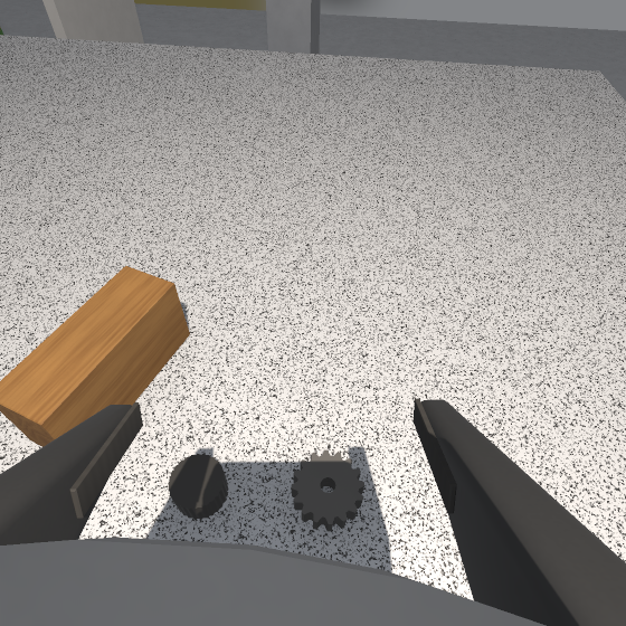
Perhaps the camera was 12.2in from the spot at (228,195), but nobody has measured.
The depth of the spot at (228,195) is 18.8in.
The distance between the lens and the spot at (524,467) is 11.1in.
